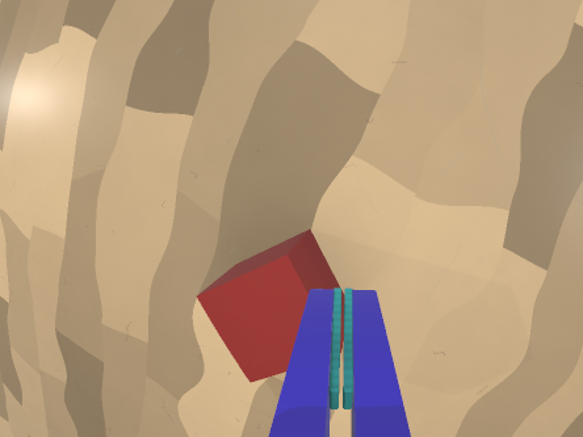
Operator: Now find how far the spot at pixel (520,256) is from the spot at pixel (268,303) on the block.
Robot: 139 mm
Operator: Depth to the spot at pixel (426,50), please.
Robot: 166 mm
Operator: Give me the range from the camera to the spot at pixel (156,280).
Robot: 231 mm
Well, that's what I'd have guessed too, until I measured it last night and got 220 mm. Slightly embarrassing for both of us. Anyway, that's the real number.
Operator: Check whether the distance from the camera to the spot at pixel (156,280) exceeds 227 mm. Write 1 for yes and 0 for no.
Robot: 0
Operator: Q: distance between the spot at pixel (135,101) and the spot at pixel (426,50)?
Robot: 167 mm
